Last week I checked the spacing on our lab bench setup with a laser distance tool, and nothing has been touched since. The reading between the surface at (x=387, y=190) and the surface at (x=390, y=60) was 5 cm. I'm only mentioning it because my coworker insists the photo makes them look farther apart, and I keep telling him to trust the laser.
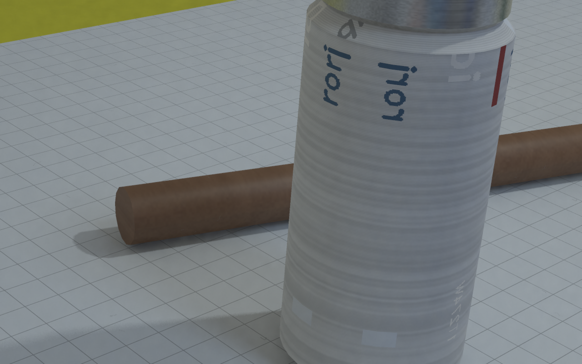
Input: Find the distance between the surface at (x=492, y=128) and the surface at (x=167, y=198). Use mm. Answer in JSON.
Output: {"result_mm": 188}
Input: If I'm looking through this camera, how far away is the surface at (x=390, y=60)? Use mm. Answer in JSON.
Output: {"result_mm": 399}
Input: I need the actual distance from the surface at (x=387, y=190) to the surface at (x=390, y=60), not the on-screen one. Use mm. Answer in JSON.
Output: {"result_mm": 50}
